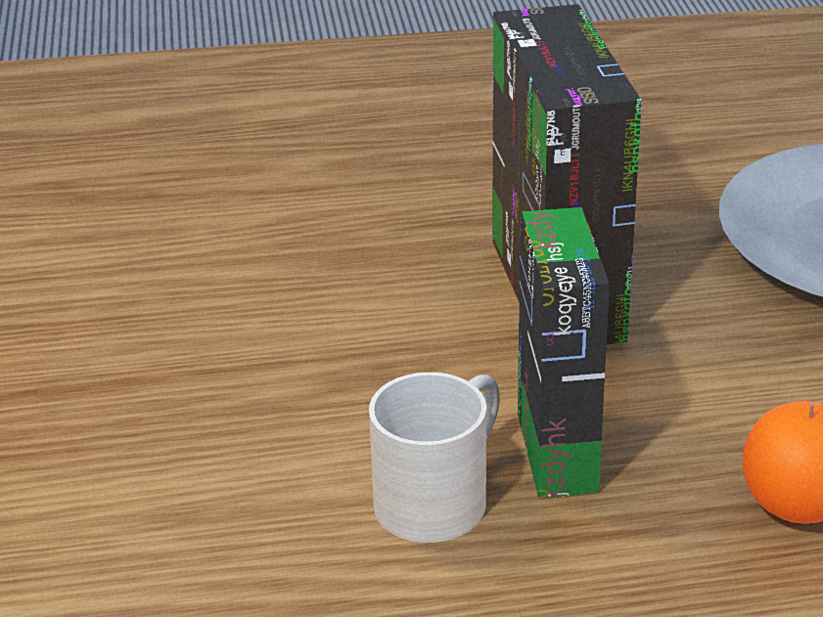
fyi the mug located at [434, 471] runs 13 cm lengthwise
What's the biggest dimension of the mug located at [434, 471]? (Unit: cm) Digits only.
13
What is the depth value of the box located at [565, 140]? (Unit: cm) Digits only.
138.5
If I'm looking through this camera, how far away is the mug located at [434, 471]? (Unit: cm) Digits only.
125.6
